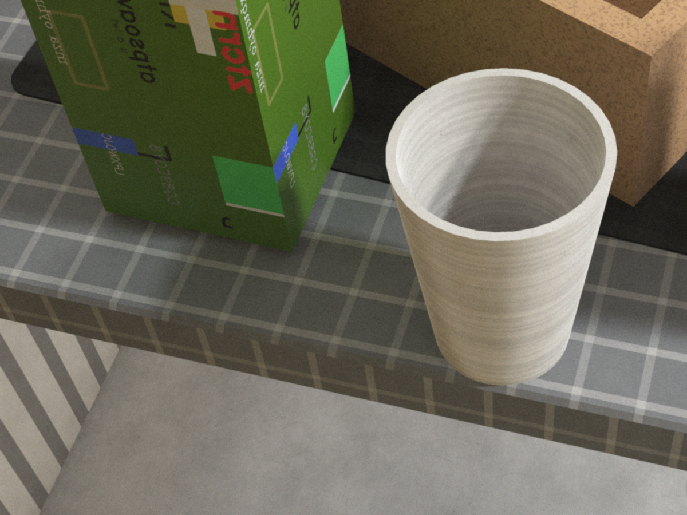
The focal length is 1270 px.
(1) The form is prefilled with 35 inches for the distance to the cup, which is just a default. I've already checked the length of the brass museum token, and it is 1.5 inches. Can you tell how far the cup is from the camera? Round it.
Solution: Its depth is about 16 inches.
